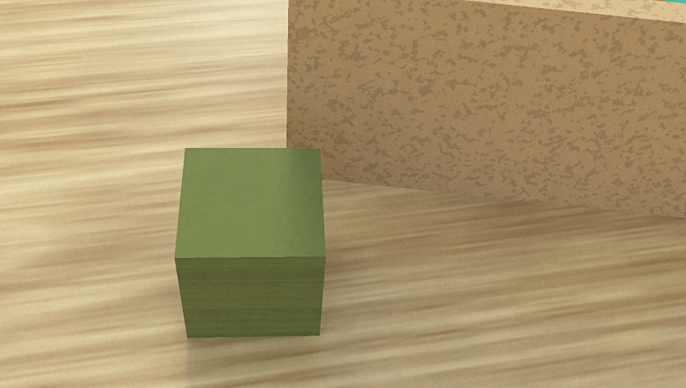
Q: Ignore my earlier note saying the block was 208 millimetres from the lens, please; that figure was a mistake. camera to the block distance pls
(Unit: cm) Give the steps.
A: True size: about 3.7 cm
Edge pixels: (175, 242), (324, 242)
Apparent size = 324 - 175 = 149 px
Focal length: about 810 px
Depth = focal length * true size / apparent size = 810 * 3.7 / 149 = 20.1 cm
